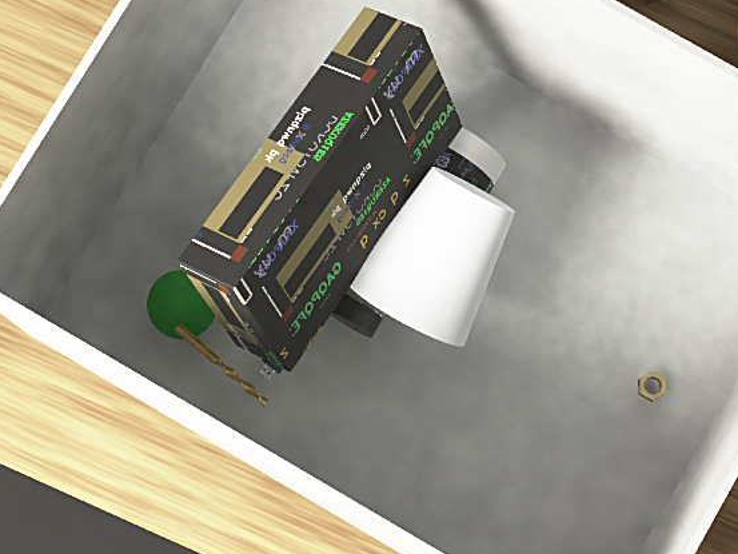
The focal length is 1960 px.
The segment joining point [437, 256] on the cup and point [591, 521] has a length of 8.5 inches.
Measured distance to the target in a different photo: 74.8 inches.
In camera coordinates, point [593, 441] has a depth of 47.4 inches.
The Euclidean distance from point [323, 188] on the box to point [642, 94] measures 8.1 inches.
